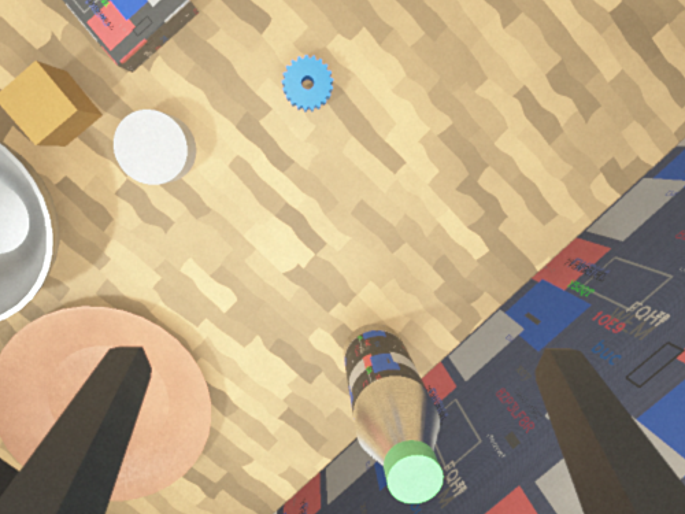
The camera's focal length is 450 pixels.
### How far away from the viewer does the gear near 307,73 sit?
32 centimeters

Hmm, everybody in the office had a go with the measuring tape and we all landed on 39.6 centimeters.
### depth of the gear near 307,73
39.6 centimeters

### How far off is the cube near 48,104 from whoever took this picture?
36.4 centimeters

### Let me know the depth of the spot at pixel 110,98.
41.1 centimeters

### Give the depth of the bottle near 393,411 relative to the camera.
33.2 centimeters

